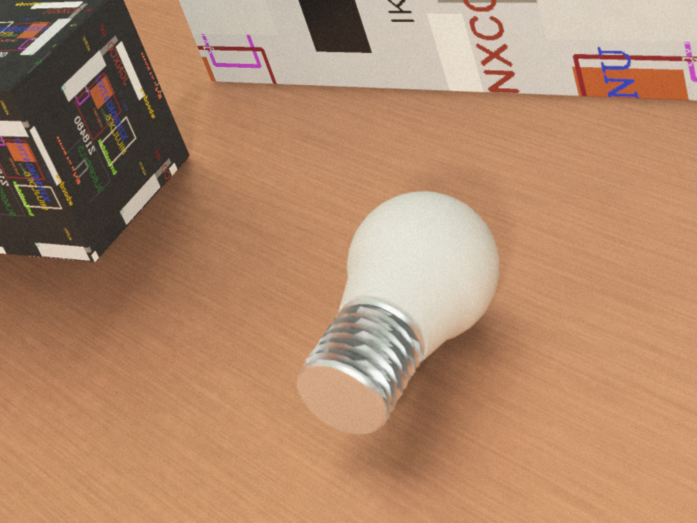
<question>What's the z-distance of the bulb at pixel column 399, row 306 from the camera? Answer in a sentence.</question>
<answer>The camera is 376 millimeters from the bulb at pixel column 399, row 306.</answer>
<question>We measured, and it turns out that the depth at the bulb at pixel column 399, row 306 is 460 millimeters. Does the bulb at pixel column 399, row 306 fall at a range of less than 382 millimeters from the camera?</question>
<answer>Nope</answer>
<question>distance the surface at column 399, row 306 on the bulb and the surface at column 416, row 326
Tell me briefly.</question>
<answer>Straight line: 9 millimeters.</answer>
